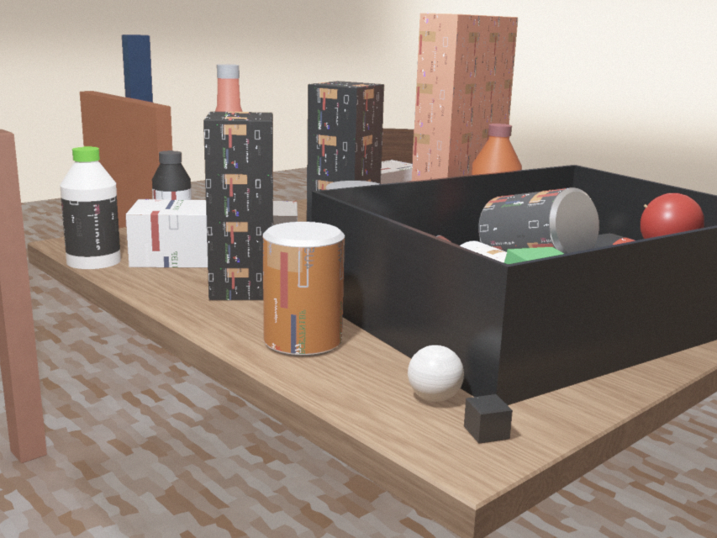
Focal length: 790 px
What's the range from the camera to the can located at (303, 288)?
69.3 cm, roughly.

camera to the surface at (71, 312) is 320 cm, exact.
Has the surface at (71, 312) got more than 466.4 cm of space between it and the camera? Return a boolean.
false

